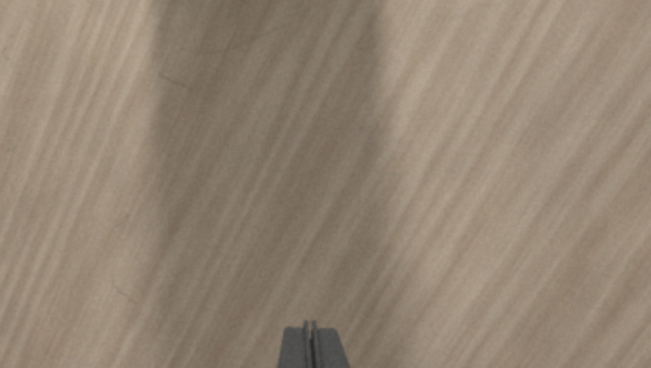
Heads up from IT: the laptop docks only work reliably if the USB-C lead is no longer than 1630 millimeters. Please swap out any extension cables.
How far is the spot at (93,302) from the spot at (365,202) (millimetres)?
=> Roughly 116 millimeters.
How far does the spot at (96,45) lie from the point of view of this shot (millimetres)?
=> 259 millimeters or so.
